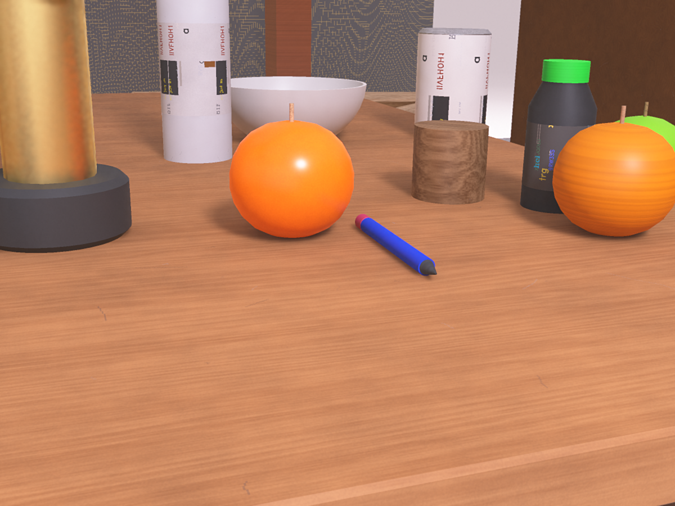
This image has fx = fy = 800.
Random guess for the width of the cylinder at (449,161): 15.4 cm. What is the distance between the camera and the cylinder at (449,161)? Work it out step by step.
True span ≈ 5.0 cm
Opposite edges: (413, 160), (486, 163)
Span in pixels = √((486 - 413)² + (163 - 160)²) = 73 px
Depth = focal length × true span / span in pixels = 800 × 5.0 / 73 = 54.8 cm
